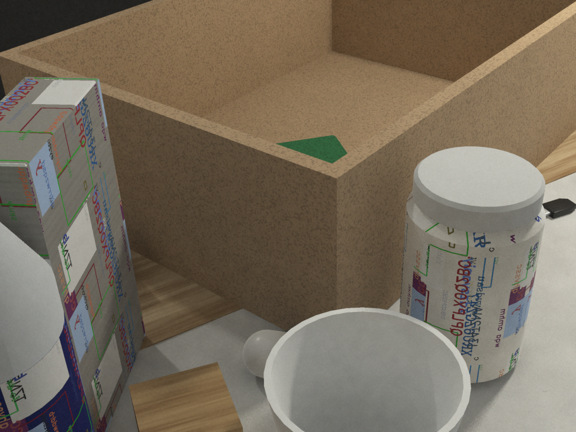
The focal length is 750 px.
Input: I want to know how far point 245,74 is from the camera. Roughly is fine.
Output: 73 cm
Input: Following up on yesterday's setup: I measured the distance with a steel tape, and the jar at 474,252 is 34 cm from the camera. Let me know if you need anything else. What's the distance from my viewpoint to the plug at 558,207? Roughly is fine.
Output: 52 cm
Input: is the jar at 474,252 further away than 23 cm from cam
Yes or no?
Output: yes
